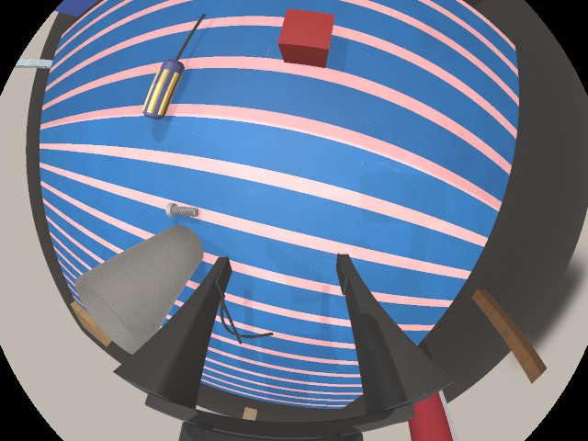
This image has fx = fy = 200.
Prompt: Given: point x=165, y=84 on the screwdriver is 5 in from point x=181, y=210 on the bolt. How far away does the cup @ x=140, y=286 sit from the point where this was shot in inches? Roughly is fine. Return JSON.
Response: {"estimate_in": 4}

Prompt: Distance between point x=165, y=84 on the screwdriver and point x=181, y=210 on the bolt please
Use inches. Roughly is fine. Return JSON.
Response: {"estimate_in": 5}

